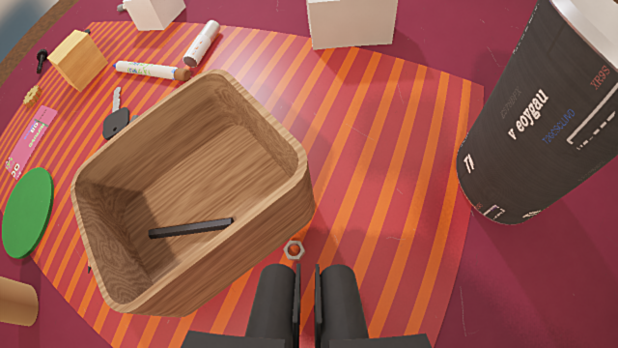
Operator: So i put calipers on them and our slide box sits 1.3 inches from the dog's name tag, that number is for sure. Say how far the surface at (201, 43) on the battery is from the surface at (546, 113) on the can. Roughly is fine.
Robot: 10 inches.
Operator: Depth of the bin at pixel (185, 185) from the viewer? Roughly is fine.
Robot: 7 inches.
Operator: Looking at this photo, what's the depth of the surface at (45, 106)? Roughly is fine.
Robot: 9 inches.
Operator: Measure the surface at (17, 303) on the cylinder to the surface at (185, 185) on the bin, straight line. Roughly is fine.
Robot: 6 inches.
